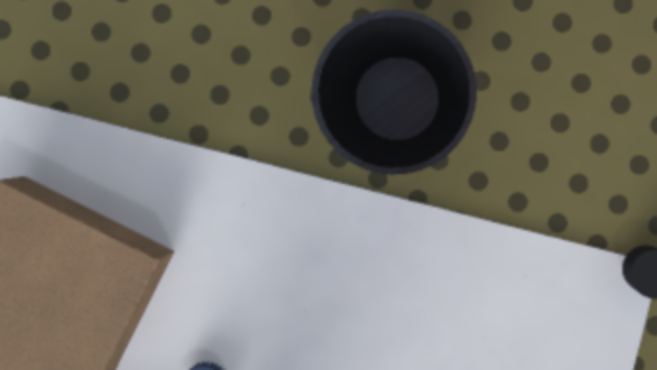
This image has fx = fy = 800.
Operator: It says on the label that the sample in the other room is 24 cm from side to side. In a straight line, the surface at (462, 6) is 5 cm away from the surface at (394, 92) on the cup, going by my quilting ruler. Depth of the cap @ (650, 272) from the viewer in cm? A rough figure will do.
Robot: ~34 cm
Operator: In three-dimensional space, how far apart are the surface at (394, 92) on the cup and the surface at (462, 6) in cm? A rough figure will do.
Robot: 5 cm
